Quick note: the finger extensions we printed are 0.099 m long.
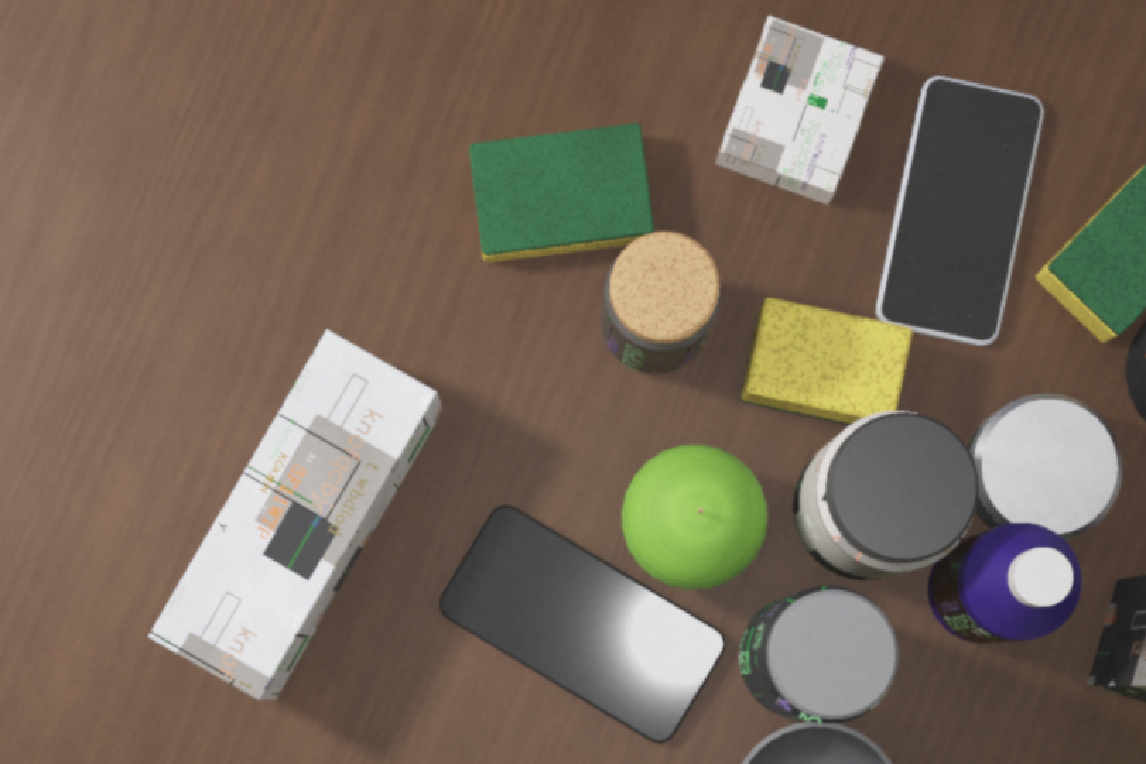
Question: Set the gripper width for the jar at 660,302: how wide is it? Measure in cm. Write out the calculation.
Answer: Depth ≈ 101.0 cm
Edge pixels: (606, 281), (711, 323)
Size in pixels = sqrt((711 - 606)^2 + (323 - 281)^2) = 113 px
Focal length ≈ 1900 px
Actual size = depth * size in pixels / focal length = 101.0 * 113 / 1900 = 6.0 cm
